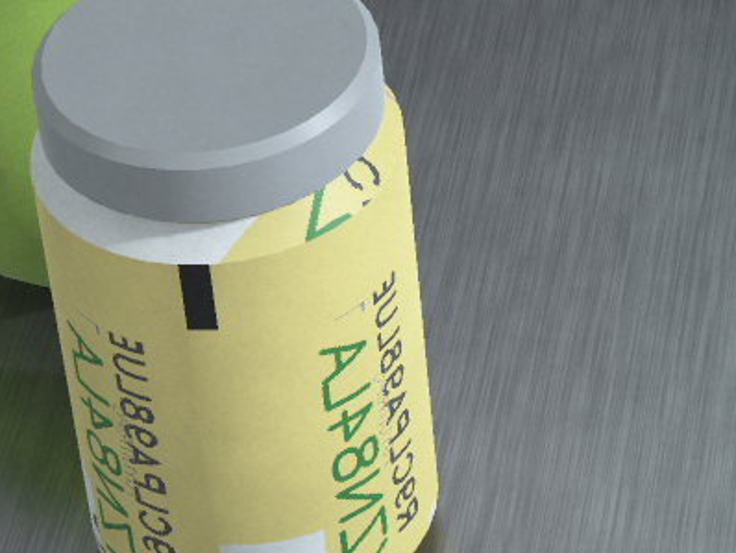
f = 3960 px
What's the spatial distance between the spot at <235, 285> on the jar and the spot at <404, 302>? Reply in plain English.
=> As the crow flies, the spot at <235, 285> on the jar to the spot at <404, 302> is 1.6 in.
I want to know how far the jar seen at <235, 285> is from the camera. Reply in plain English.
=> The jar seen at <235, 285> has a depth from the camera of 25.7 in.
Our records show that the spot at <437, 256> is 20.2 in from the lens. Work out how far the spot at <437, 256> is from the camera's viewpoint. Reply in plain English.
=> The camera is separated from the spot at <437, 256> by 20.2 in.
